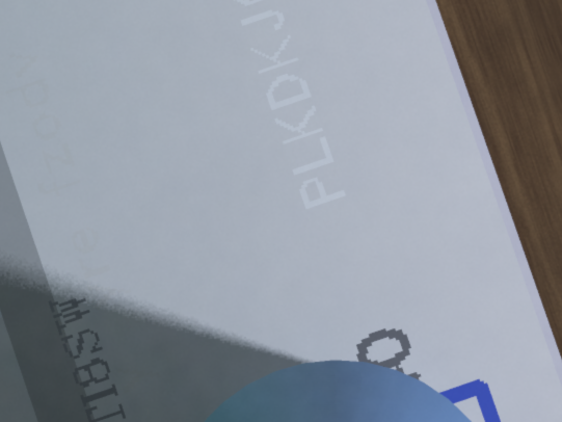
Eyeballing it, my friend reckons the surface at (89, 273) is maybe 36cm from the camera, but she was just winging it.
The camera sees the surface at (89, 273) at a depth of 76.1cm.
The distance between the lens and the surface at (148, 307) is 76cm.
